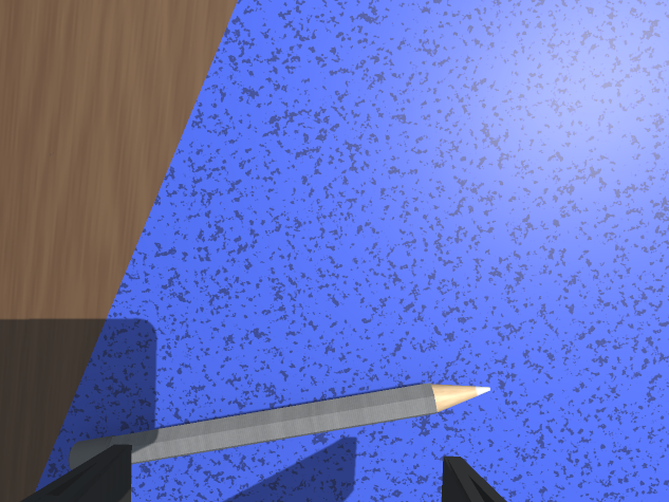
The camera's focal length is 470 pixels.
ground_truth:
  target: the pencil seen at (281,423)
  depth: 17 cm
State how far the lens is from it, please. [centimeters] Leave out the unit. 17
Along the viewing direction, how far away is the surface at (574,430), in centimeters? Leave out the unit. 17.7
